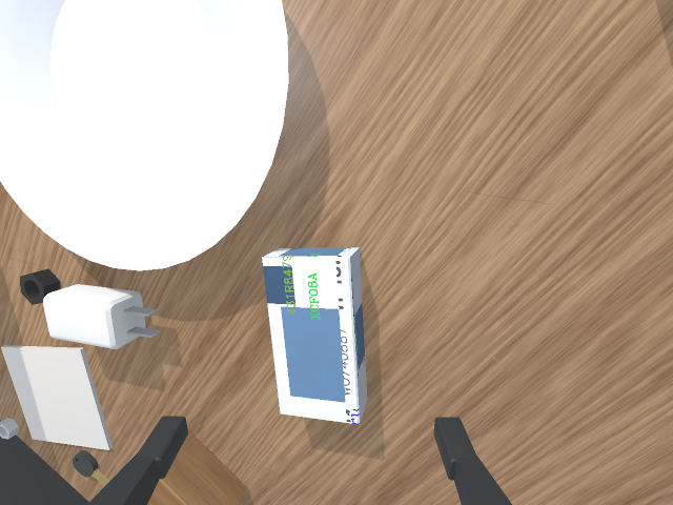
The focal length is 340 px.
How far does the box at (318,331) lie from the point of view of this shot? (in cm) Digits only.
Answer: 15.1
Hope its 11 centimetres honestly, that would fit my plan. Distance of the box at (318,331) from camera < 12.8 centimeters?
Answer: no
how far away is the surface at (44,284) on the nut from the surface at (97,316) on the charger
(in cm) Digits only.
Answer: 6
